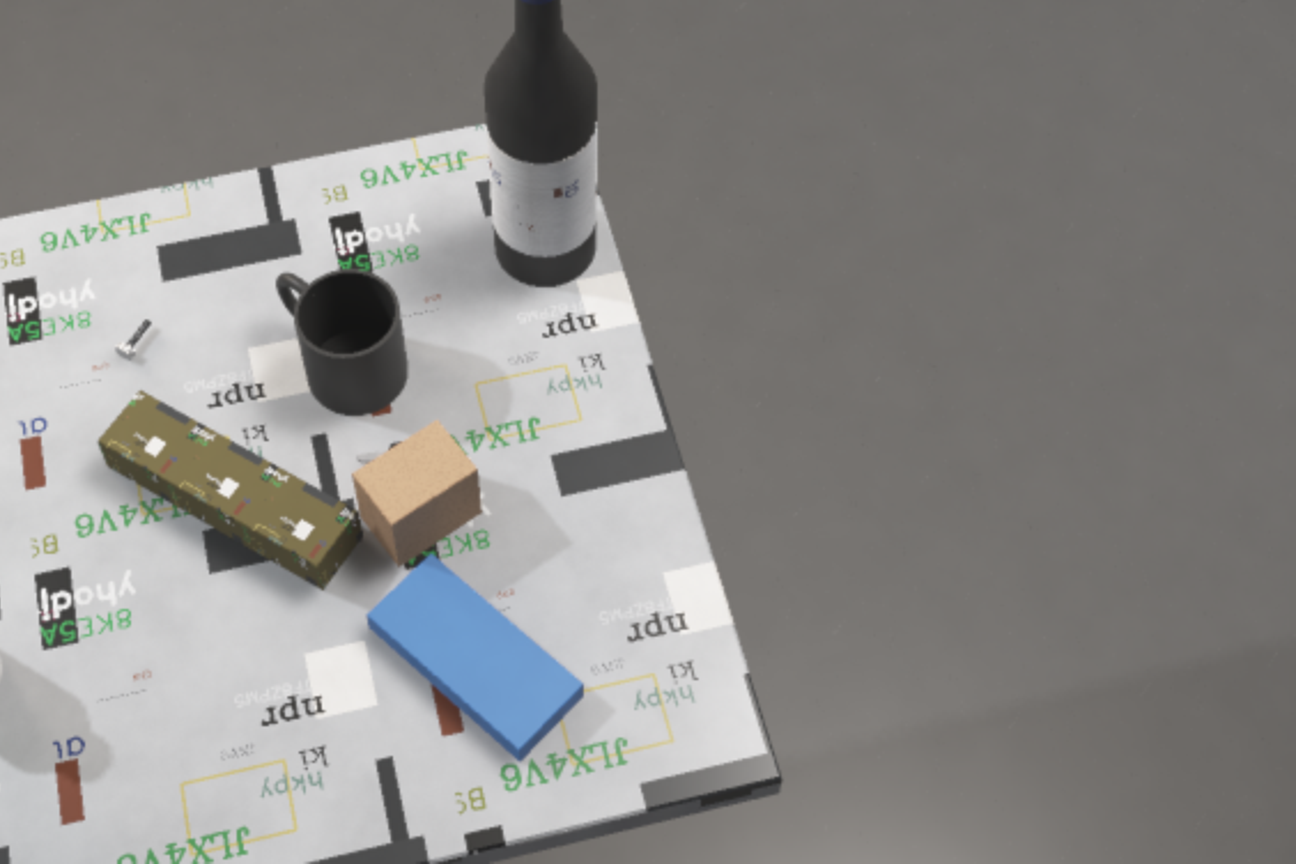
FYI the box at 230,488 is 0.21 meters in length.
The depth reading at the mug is 1.62 meters.
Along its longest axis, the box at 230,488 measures 0.21 meters.
